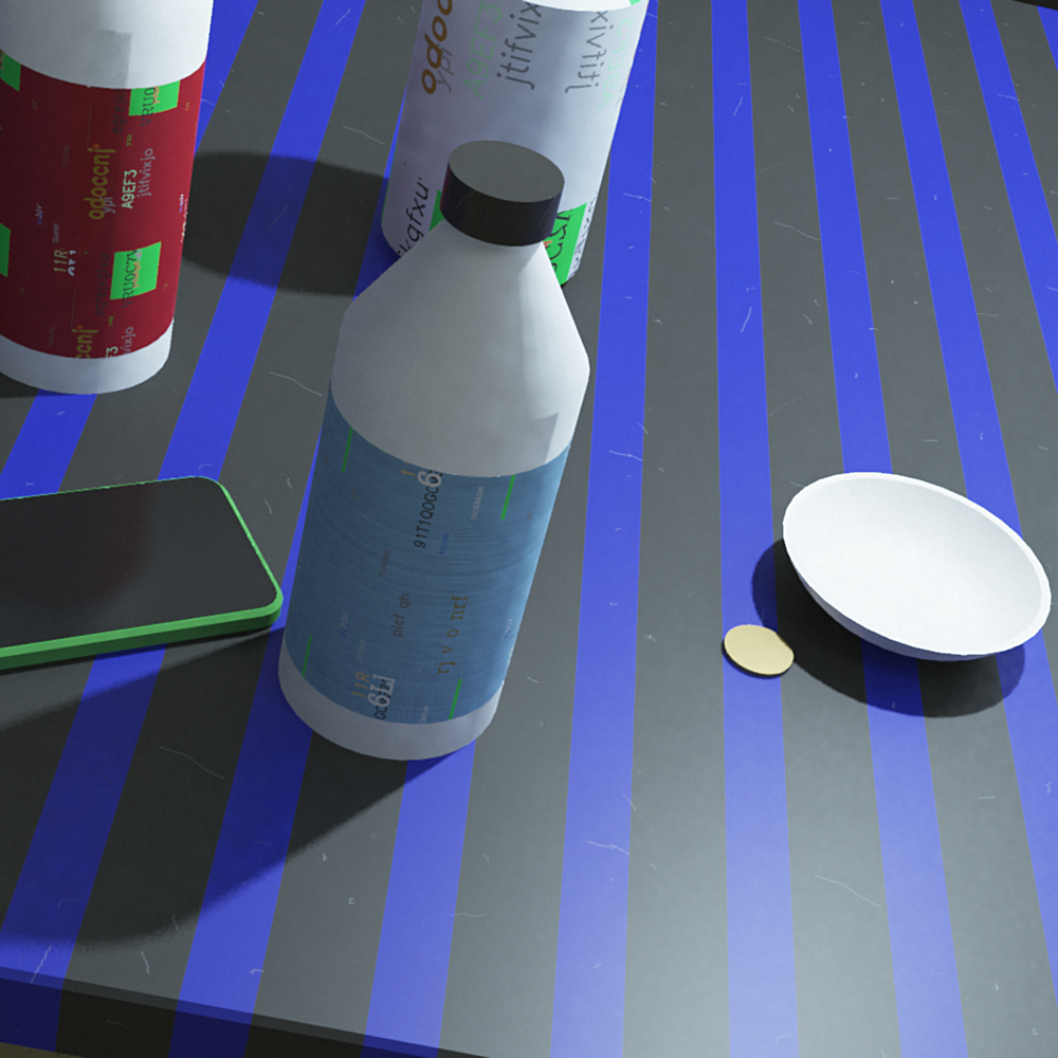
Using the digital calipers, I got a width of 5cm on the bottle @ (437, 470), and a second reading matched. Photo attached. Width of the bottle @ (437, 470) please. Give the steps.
True size ≈ 5.0 cm (as stated)
Answer: 5.0 cm
